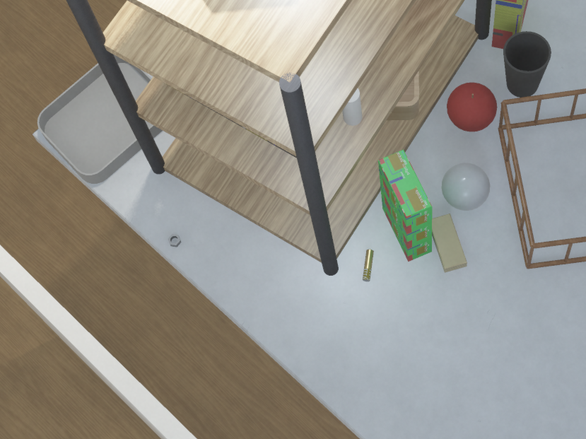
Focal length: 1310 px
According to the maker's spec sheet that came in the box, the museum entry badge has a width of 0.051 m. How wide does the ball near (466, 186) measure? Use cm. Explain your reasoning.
Distance from the camera ≈ 180.1 cm
Opposite edges: (442, 186), (489, 186)
Size in pixels = 489 - 442 = 47 px
Physical size = distance from the camera * size in pixels / focal length = 180.1 * 47 / 1310 = 6.5 cm
